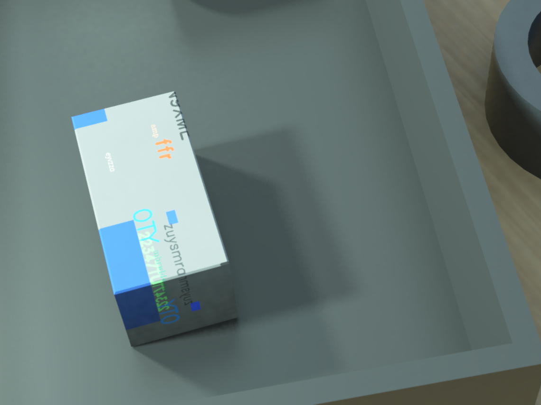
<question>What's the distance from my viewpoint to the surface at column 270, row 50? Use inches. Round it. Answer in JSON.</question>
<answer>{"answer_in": 25}</answer>
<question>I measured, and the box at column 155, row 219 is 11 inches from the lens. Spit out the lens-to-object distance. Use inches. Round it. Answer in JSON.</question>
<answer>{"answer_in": 11}</answer>
